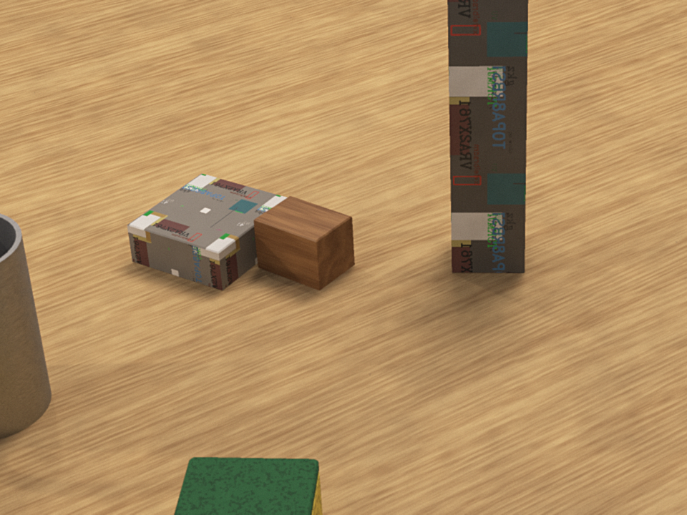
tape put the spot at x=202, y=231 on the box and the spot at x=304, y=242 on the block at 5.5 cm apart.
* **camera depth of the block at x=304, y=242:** 74 cm
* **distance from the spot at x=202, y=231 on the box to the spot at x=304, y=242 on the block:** 5.5 cm
